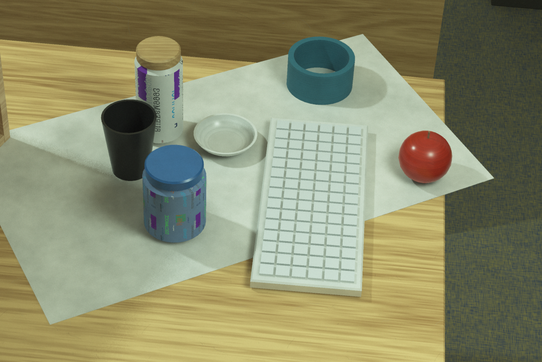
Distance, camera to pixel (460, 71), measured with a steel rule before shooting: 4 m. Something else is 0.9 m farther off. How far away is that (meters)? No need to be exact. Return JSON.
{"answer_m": 4.9}
